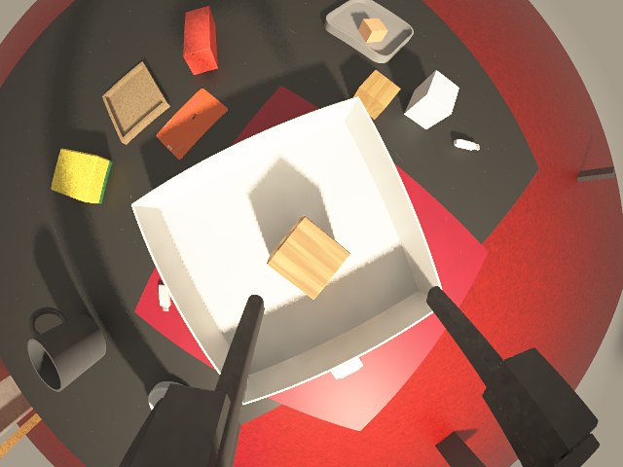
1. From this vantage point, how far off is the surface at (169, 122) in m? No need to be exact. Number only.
0.25
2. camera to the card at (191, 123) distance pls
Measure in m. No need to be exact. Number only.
0.26
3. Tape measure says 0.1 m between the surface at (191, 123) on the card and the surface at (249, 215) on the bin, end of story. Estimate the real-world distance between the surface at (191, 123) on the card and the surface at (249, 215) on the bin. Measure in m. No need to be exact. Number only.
0.1
